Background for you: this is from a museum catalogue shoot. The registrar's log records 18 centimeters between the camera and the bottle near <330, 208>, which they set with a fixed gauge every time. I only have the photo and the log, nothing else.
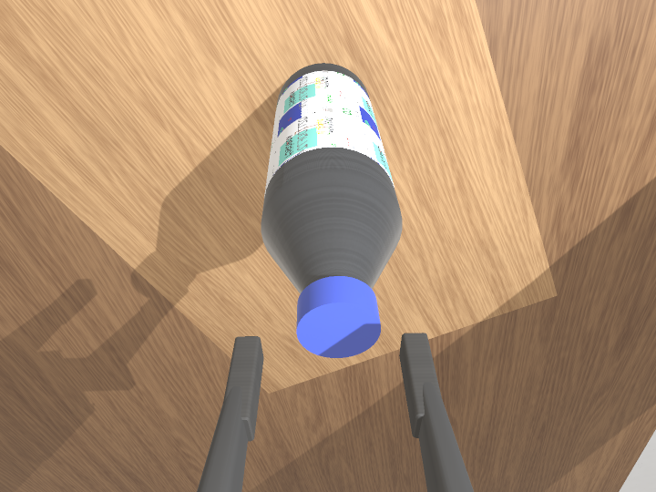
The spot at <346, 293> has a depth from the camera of 15.6 centimeters.
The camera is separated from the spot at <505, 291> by 43 centimeters.
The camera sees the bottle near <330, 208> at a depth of 18 centimeters.
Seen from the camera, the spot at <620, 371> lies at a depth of 51.8 centimeters.
